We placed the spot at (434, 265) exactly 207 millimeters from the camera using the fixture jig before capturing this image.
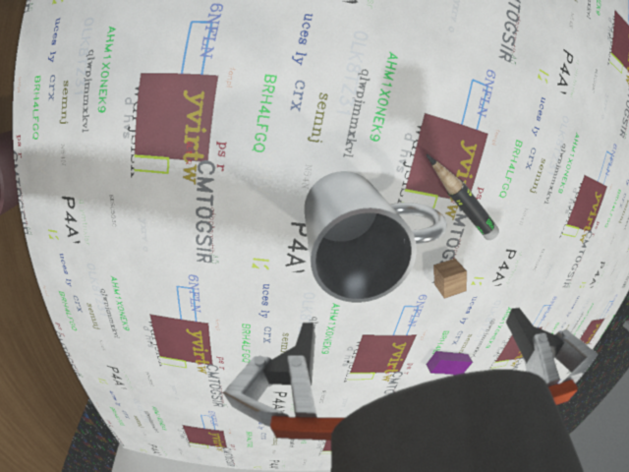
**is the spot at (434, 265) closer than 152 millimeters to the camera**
No.

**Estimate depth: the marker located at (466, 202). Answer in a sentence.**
That's 174 millimeters.

